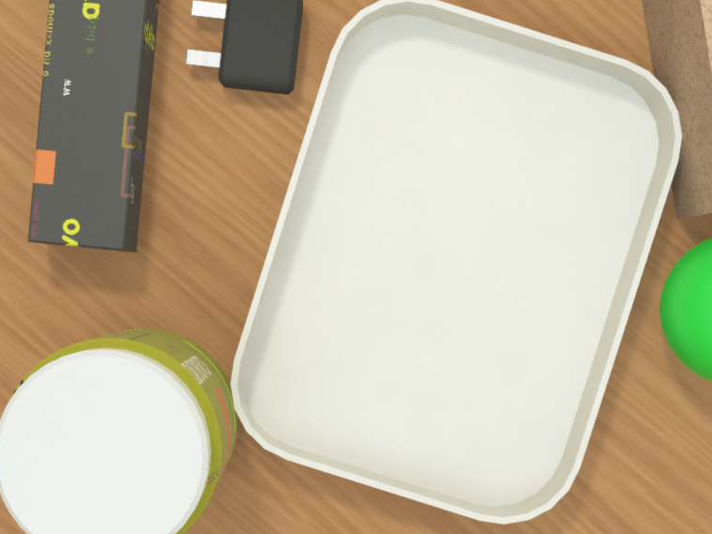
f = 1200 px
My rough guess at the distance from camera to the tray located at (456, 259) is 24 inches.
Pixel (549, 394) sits 21.7 inches from the camera.
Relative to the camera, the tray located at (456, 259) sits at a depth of 21.7 inches.
